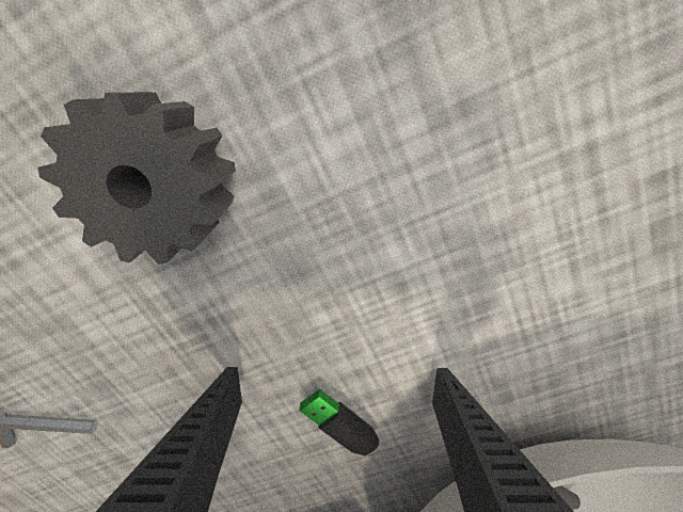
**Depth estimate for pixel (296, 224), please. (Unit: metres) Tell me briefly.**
About 0.123 m from the camera.

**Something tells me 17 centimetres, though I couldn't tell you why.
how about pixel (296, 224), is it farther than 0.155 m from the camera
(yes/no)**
No.

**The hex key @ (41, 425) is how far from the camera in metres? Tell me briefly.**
About 0.156 m.

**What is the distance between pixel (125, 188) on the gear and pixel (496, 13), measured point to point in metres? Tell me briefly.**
Straight line: 0.114 m.

